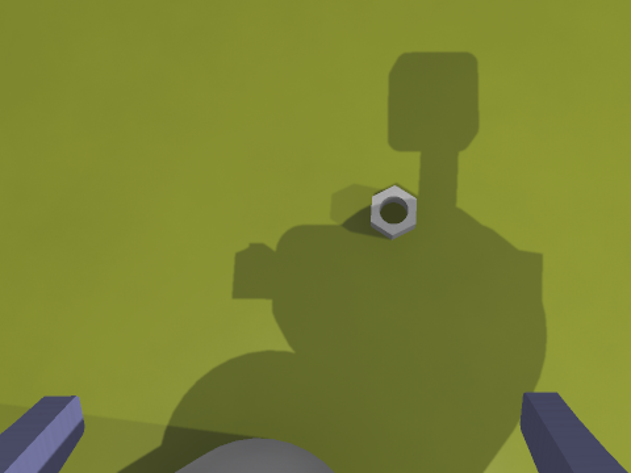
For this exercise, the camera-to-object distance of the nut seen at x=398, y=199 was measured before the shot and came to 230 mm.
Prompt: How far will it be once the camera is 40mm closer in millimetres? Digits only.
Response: 190

